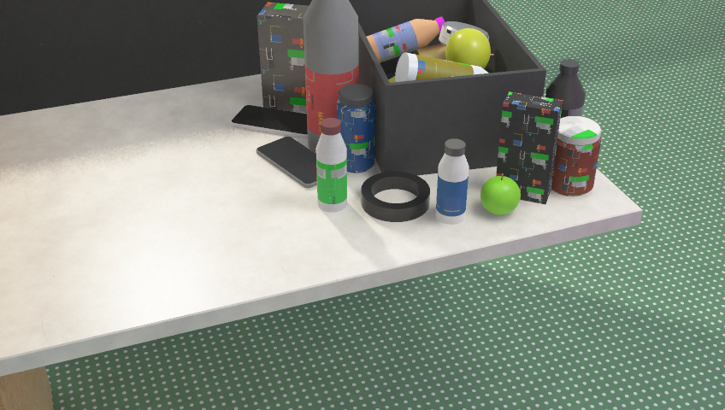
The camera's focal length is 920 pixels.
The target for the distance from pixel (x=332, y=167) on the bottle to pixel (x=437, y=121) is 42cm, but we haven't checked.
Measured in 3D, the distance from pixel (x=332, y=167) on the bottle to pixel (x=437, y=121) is 20cm.
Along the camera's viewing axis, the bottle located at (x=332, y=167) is 138cm out.
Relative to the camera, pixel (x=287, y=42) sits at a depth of 162cm.
